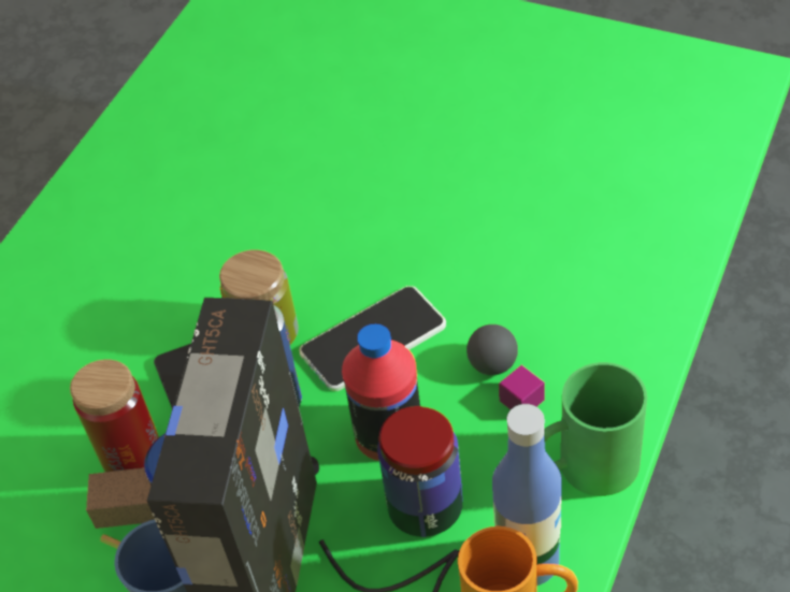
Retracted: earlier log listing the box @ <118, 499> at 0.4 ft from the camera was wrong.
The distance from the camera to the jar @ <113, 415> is 4.1 ft.
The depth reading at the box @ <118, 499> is 4.3 ft.
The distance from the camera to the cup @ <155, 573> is 4.1 ft.
